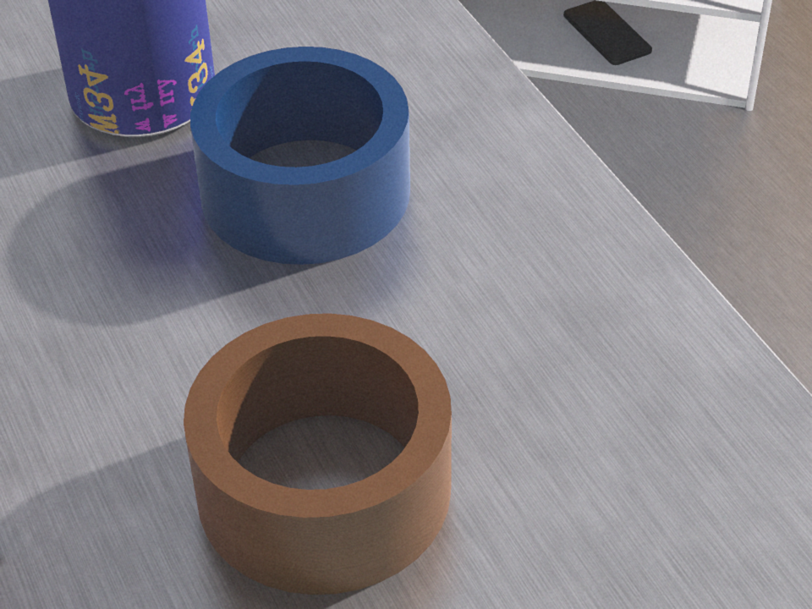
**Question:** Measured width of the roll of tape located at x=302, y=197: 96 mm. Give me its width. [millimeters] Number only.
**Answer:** 96

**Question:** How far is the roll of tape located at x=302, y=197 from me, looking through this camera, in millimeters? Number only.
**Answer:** 704

